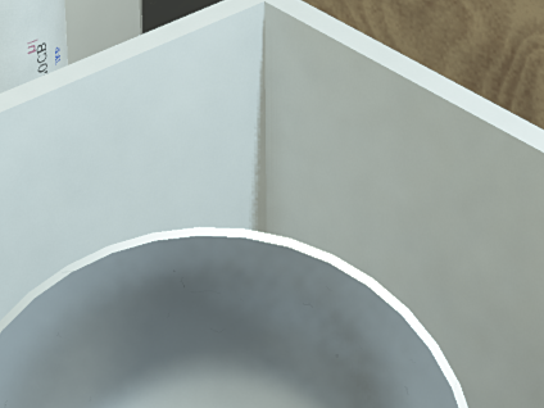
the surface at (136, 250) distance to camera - 103.1 cm
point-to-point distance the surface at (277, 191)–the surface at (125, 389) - 16.2 cm
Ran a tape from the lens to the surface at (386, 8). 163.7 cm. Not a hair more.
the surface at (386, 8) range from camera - 163.7 cm
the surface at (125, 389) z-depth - 115.4 cm
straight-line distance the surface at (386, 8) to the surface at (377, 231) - 40.4 cm
